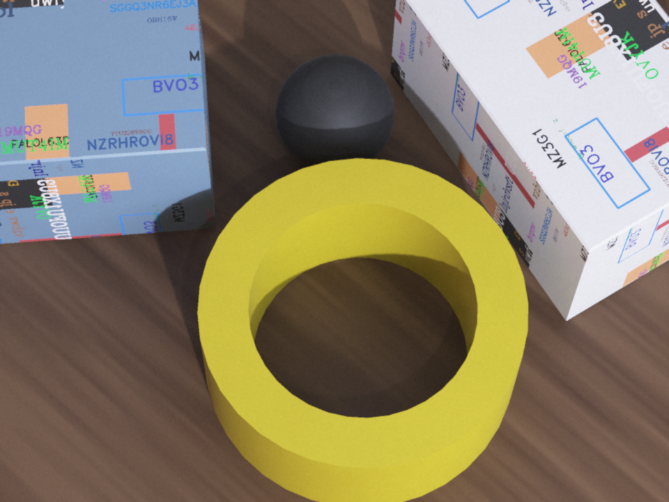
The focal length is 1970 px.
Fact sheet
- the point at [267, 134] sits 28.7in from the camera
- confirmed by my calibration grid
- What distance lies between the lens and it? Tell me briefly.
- Depth: 28.7in.
